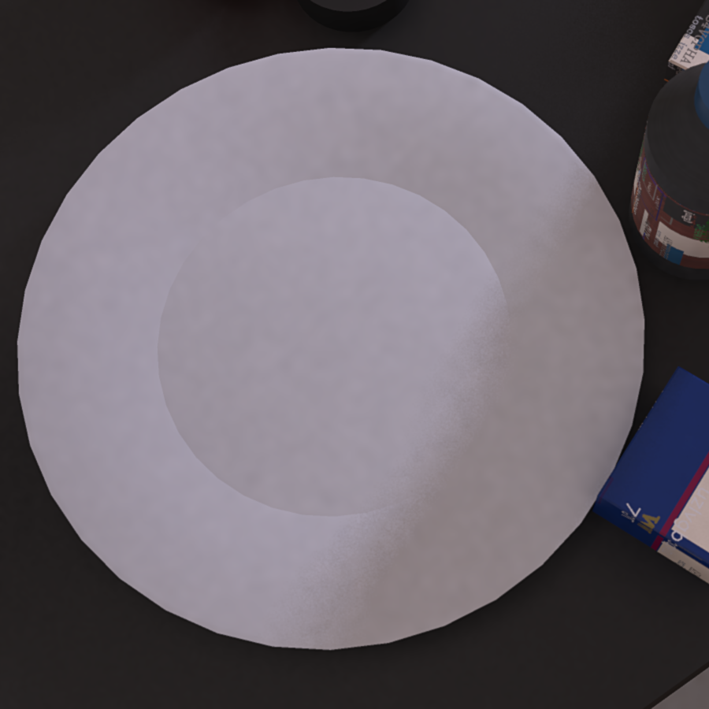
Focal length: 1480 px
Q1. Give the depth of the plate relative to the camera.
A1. 637 millimetres.

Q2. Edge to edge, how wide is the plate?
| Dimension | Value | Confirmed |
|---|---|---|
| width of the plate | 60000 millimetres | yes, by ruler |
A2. I think there's been a mix-up: it looks like 264 millimetres, not 60000 millimetres.

